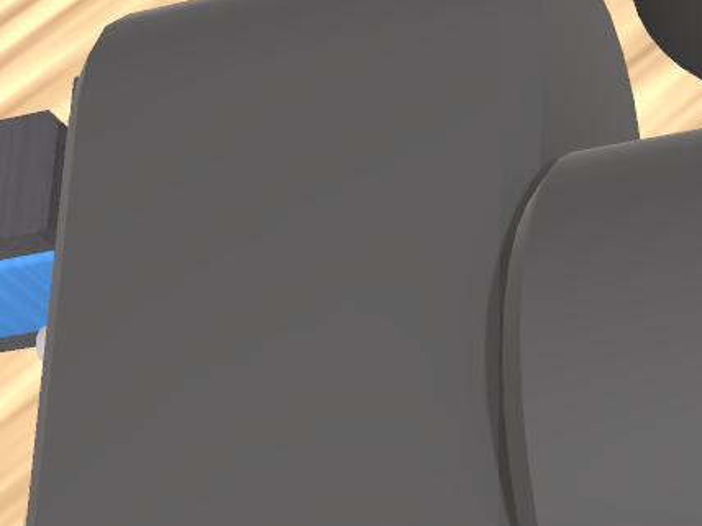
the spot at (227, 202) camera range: 24.9 cm.
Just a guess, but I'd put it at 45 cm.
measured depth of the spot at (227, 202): 24.9 cm.
